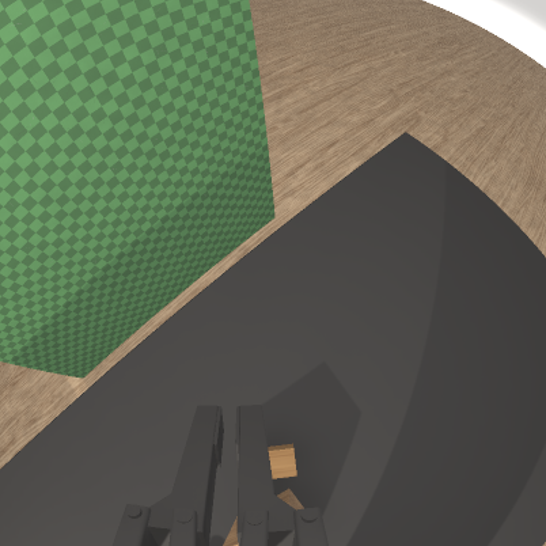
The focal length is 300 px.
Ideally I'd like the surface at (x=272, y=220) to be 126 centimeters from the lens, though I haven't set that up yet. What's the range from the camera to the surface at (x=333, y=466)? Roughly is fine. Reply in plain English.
Roughly 22 centimeters.
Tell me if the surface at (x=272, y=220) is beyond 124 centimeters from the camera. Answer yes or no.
No.
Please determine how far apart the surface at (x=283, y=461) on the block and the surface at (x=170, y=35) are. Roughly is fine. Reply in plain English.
Around 58 centimeters, point to point.
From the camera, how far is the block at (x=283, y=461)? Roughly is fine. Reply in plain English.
Close to 20 centimeters.
